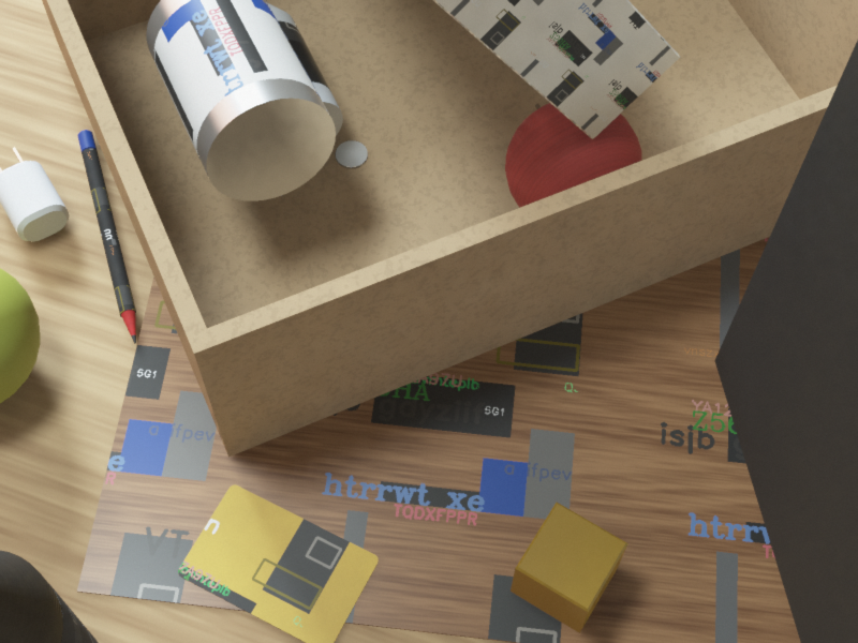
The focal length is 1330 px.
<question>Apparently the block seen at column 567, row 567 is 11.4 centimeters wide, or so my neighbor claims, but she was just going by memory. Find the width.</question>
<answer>4 centimeters</answer>
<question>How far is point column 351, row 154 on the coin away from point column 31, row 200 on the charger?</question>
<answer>18 centimeters</answer>
